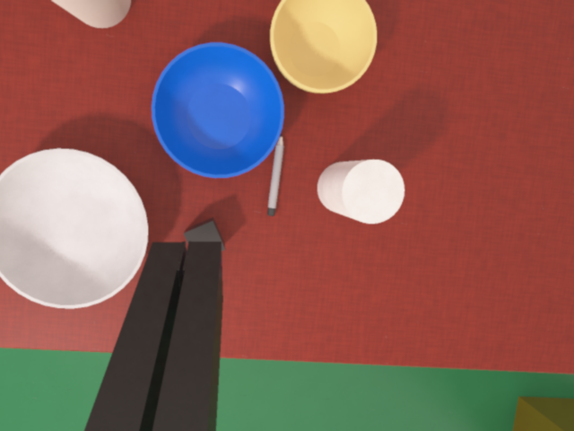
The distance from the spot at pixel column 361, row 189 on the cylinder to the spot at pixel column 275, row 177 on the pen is 10 cm.
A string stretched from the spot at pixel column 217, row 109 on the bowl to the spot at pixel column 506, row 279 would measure 38.1 cm.
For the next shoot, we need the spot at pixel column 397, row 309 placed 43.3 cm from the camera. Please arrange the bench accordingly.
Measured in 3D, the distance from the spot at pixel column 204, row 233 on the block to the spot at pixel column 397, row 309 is 23.9 cm.
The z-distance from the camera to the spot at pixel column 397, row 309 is 44.7 cm.
